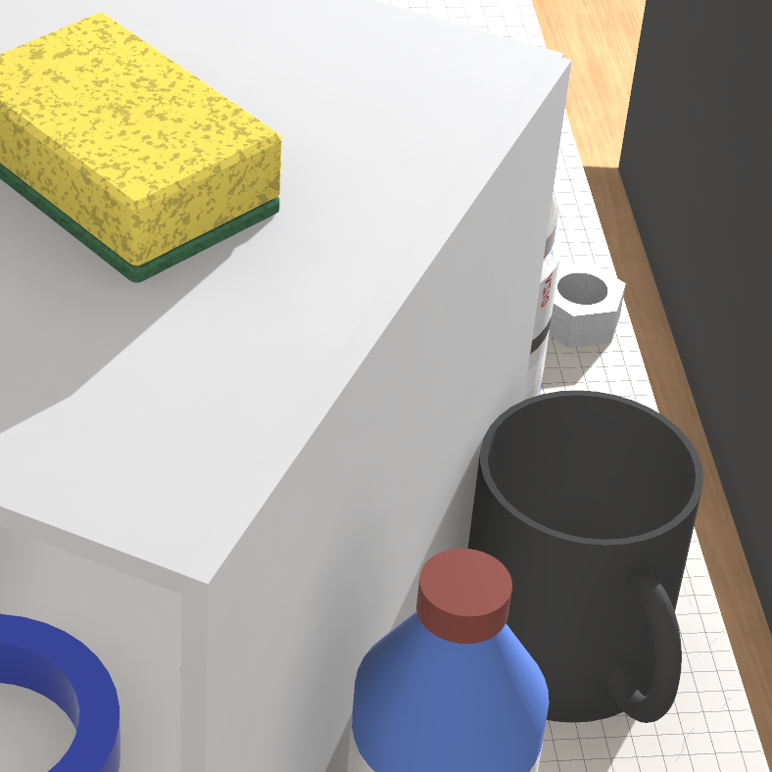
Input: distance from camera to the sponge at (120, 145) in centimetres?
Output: Approximately 71 cm.
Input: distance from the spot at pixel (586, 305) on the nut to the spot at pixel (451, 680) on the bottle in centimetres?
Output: Approximately 38.8 cm.
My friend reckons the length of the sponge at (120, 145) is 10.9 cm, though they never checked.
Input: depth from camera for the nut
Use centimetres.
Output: Approximately 107.1 cm.
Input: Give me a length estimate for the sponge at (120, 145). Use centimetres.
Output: Approximately 10.2 cm.
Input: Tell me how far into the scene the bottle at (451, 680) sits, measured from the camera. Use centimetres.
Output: Approximately 71.8 cm.
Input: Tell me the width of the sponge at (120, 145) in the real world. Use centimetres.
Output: Approximately 6.9 cm.
